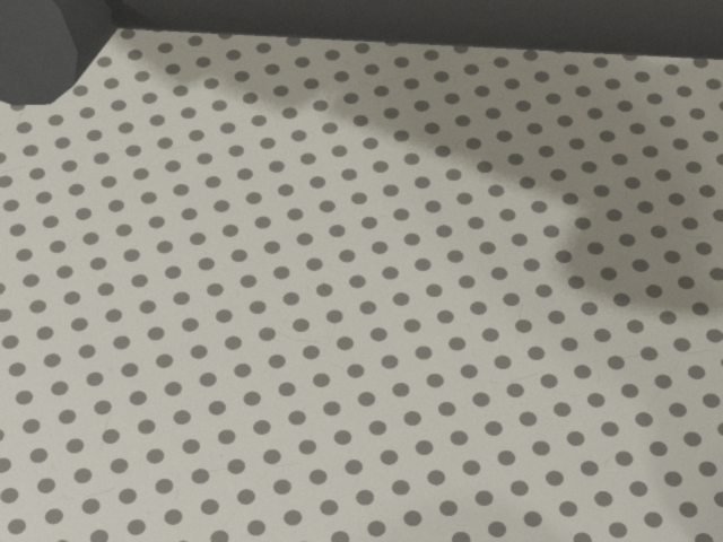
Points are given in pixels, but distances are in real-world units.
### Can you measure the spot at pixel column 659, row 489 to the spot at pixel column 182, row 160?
approx. 29.6 cm

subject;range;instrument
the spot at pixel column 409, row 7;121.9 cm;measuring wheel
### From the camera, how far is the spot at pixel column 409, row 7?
121.9 cm

